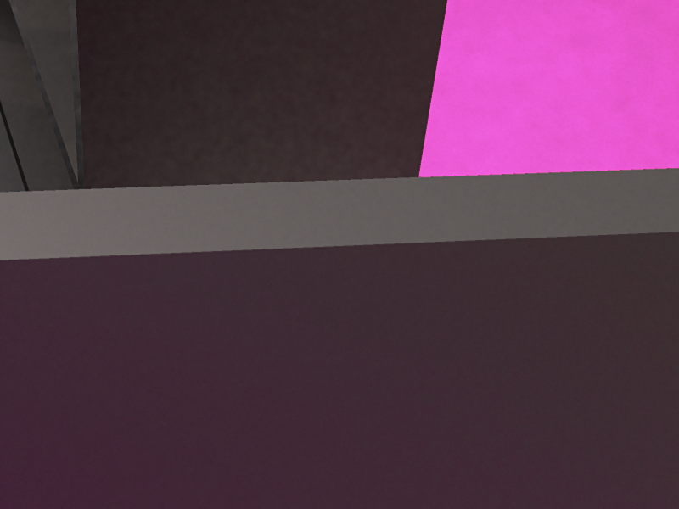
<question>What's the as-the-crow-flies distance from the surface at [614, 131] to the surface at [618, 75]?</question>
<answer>12.3 centimeters.</answer>
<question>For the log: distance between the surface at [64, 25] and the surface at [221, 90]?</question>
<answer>14.8 centimeters.</answer>
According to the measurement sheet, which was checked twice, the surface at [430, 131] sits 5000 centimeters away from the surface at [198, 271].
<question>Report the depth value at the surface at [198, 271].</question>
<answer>35.9 centimeters.</answer>
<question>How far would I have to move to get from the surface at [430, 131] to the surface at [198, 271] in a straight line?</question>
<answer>About 197.6 centimeters, going by the photo. Is 5000 centimeters a typo?</answer>
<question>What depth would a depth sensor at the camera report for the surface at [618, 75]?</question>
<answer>243.3 centimeters.</answer>
